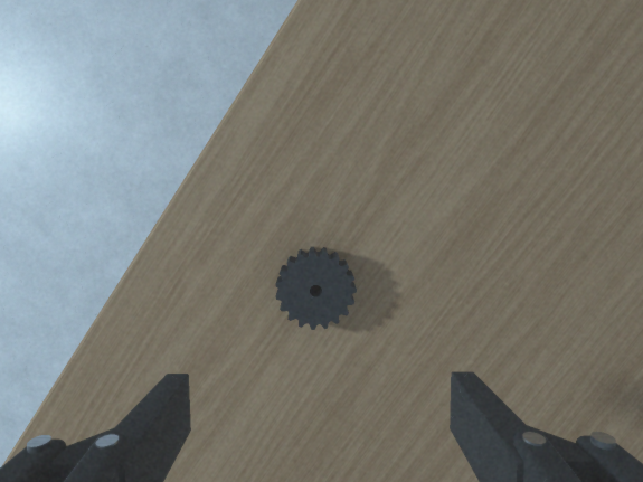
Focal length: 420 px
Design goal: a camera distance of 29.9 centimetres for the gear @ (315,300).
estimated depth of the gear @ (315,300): 23.2 centimetres
